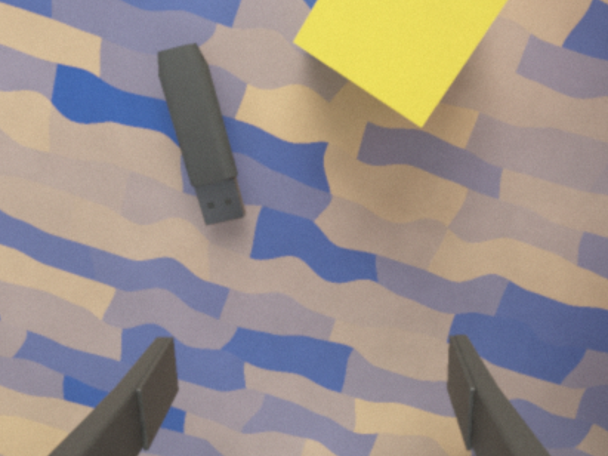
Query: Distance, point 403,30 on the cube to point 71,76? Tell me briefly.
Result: A string stretched from point 403,30 on the cube to point 71,76 would measure 9.9 cm.
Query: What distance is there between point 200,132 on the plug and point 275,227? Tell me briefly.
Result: Between point 200,132 on the plug and point 275,227, the distance is 3.6 cm.
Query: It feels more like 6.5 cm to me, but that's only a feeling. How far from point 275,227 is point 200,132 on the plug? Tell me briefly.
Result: A string stretched from point 200,132 on the plug to point 275,227 would measure 3.6 cm.
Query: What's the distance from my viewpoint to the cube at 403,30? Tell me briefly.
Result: The z-distance from the camera to the cube at 403,30 is 13 cm.
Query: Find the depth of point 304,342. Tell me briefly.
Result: The camera is separated from point 304,342 by 19 cm.
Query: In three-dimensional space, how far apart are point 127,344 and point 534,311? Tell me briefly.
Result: Straight-line distance, point 127,344 to point 534,311: 13.2 cm.
